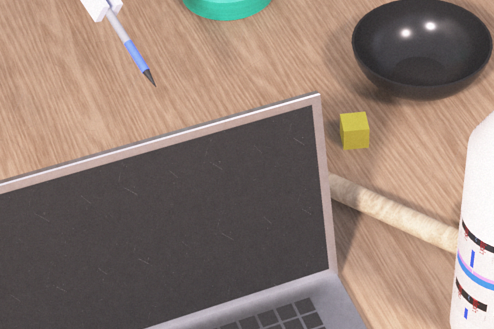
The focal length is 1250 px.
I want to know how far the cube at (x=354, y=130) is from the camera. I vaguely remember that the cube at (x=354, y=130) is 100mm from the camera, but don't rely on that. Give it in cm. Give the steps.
Actual size ≈ 3.2 cm
Endpoints: (339, 132), (368, 129)
Size in pixels = sqrt((368 - 339)^2 + (132 - 129)^2) = 29 px
Distance = focal length * actual size / size in pixels = 1250 * 3.2 / 29 = 137.9 cm
